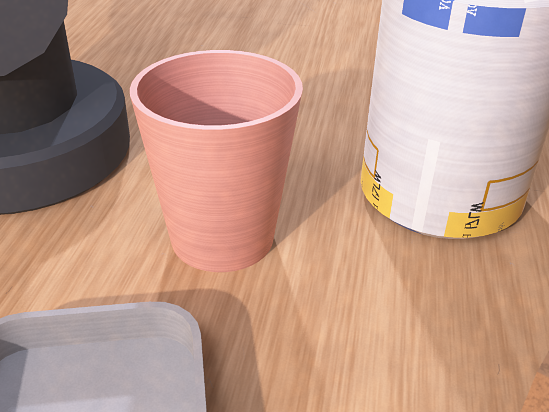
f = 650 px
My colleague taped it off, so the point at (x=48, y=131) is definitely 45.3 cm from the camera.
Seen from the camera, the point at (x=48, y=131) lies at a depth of 45.3 cm.
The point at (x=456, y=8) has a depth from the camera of 34.4 cm.
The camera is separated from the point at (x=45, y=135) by 44.9 cm.
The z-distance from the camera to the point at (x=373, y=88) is 42.8 cm.
